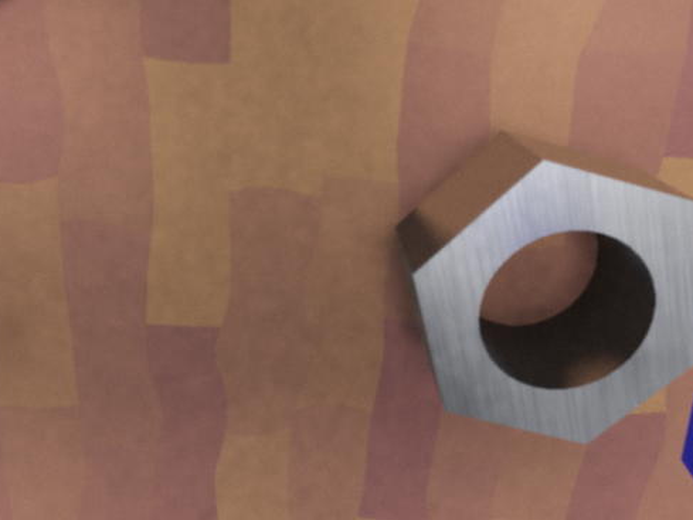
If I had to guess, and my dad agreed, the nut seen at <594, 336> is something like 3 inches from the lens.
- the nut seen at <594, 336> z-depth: 4 inches
